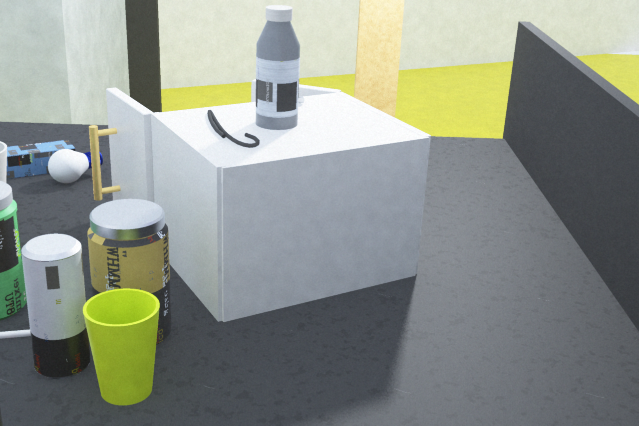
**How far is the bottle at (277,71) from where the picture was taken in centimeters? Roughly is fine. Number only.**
93

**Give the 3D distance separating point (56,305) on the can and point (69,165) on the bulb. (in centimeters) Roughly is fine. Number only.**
51

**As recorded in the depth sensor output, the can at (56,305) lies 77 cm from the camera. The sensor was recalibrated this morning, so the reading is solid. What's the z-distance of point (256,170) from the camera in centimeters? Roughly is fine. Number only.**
86

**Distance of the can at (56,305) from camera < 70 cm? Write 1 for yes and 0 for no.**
0

